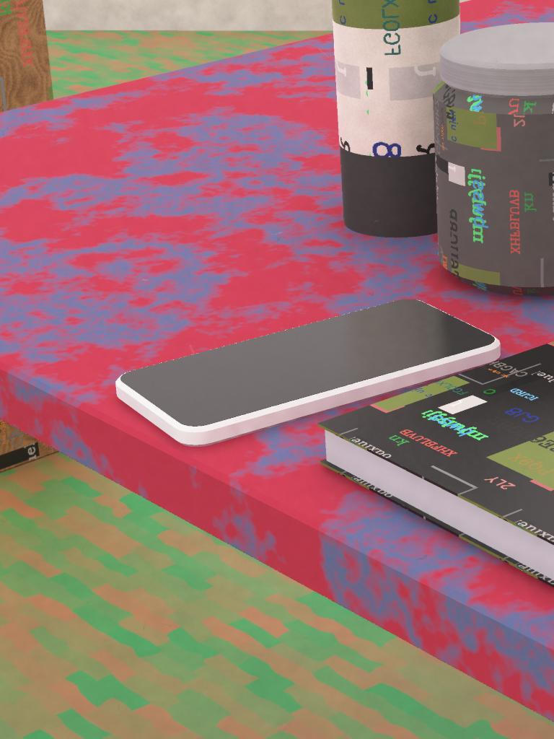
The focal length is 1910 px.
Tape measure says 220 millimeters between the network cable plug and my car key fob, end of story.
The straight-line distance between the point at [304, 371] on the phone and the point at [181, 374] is 48 millimeters.
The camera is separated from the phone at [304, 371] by 746 millimeters.
